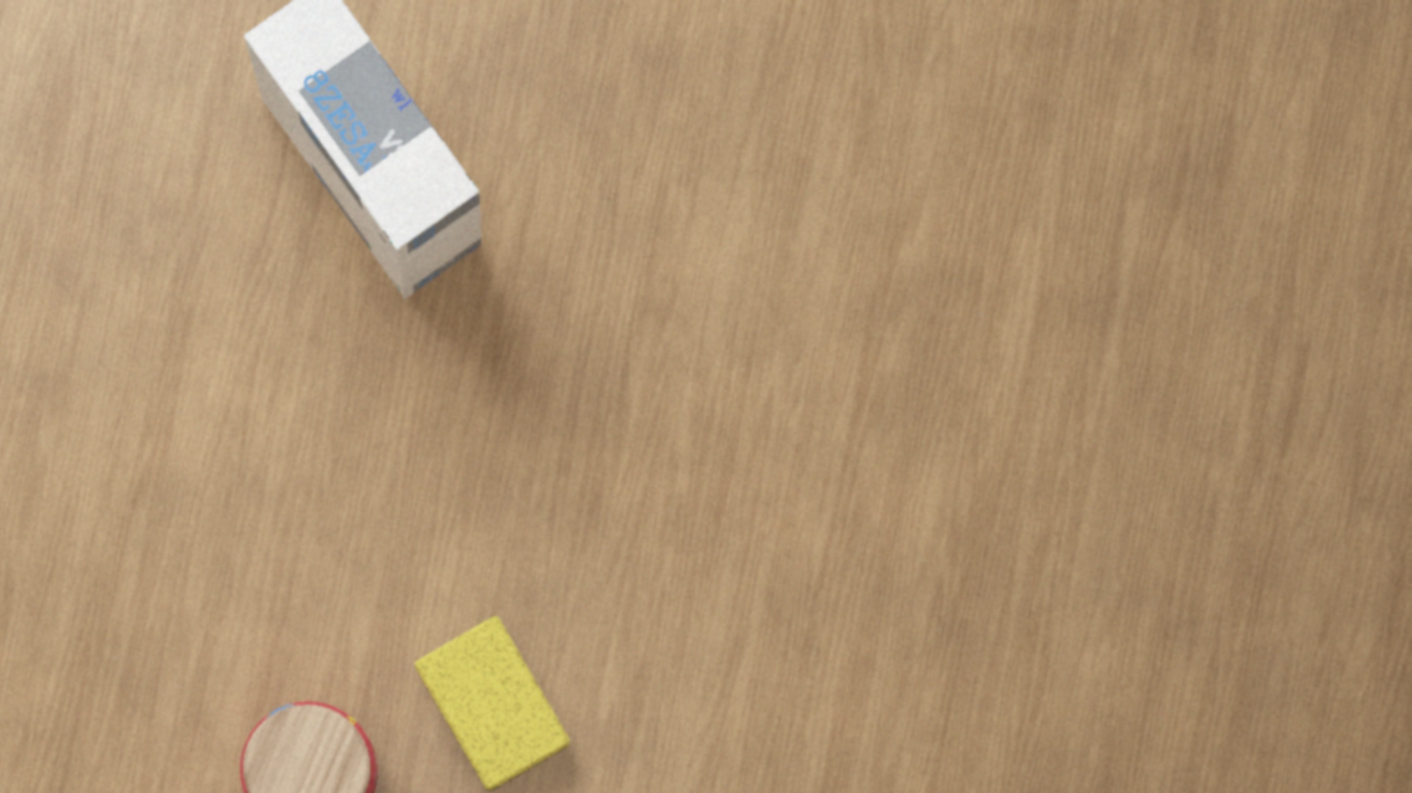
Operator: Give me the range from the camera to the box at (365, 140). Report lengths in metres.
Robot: Roughly 2.68 m.
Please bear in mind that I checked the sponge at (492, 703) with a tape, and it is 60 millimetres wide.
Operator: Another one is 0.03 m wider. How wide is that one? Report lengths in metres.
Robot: It works out to 0.09 m.
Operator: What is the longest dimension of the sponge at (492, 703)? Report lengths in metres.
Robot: It's 0.09 m long.
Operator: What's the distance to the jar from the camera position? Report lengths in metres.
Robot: The camera is 2.78 m from the jar.
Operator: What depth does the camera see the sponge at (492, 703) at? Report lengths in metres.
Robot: 2.85 m.
